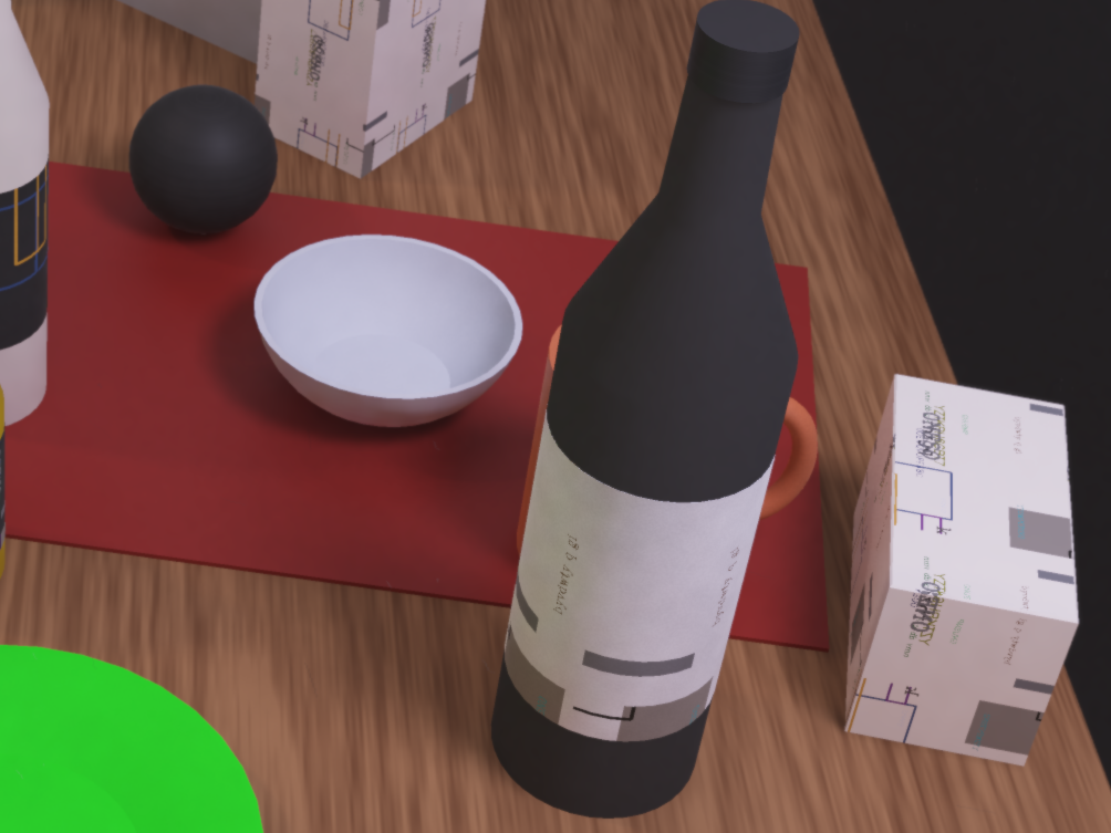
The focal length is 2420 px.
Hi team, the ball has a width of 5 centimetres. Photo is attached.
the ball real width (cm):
5
